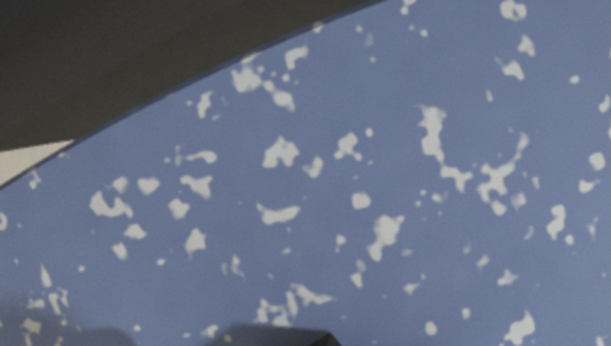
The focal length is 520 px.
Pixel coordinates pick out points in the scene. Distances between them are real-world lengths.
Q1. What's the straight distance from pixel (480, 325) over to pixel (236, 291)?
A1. 68 millimeters.

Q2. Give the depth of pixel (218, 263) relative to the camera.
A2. 138 millimeters.

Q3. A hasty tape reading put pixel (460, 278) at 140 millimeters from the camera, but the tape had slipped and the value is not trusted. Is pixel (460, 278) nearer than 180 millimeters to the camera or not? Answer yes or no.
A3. Yes.

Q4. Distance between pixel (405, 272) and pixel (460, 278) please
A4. 15 millimeters.

